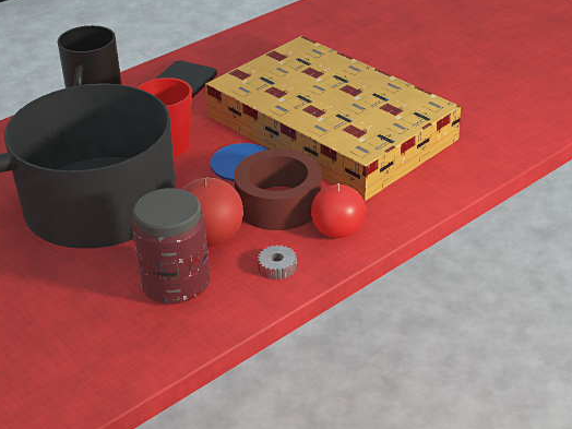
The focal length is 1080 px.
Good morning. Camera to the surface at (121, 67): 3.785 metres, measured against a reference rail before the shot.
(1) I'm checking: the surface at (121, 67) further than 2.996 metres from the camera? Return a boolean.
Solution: True
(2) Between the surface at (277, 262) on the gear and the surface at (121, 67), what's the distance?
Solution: 2.527 metres.
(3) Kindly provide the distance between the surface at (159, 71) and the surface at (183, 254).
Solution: 0.6 metres.
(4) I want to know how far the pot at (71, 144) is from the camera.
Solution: 1.59 metres.
